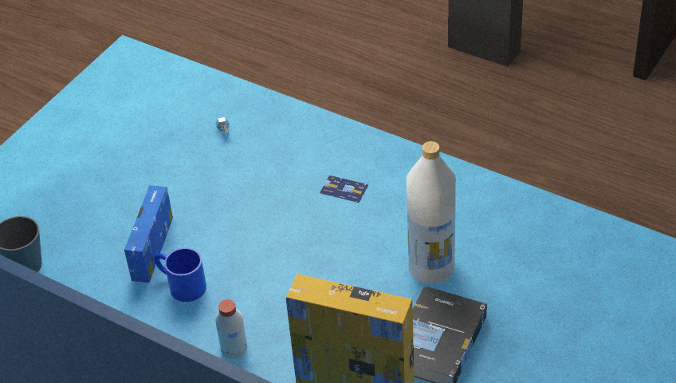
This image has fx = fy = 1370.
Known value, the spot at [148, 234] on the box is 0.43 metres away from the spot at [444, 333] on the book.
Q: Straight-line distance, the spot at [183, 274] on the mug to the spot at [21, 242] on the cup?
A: I get 0.24 metres.
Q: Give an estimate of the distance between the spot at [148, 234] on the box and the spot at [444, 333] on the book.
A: 0.43 metres
